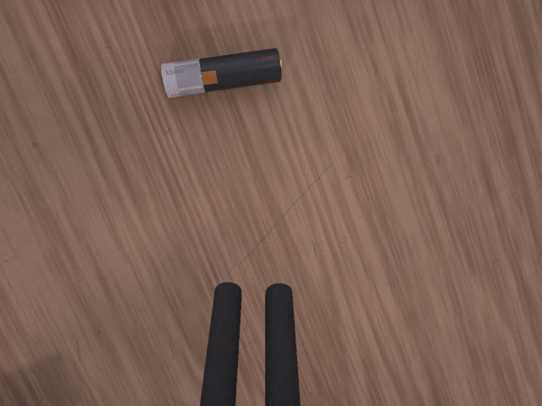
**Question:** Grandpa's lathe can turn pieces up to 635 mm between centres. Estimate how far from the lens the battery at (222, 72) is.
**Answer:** Around 181 mm

